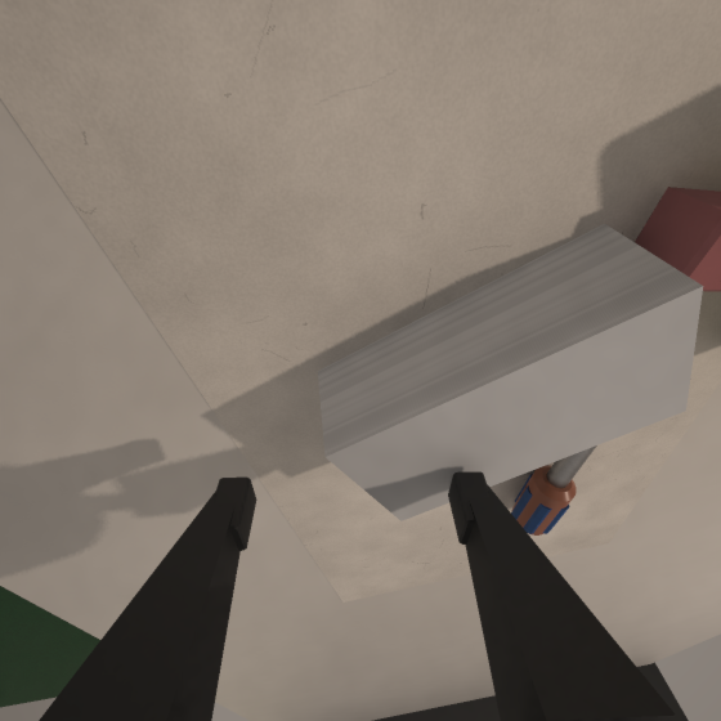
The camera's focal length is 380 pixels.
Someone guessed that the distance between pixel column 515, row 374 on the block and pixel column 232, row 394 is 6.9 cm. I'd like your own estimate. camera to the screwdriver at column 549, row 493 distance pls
approximately 17.4 cm
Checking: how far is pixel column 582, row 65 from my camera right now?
approximately 7.9 cm
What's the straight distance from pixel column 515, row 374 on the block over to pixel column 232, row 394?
approximately 8.7 cm
